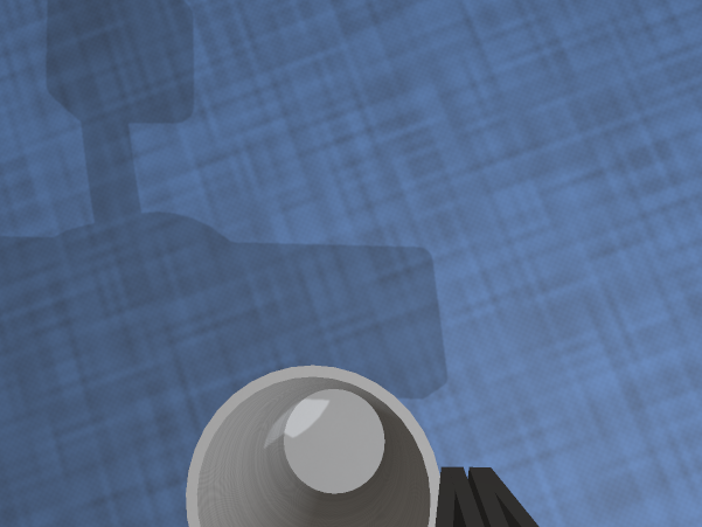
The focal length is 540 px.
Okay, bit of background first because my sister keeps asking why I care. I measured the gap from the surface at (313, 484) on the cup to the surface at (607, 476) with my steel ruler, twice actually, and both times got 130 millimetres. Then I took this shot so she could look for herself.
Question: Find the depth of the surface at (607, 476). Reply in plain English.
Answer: 241 millimetres.

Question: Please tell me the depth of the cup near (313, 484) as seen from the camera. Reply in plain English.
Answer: The depth is 241 millimetres.

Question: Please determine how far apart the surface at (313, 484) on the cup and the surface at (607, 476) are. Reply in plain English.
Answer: I get 130 millimetres.

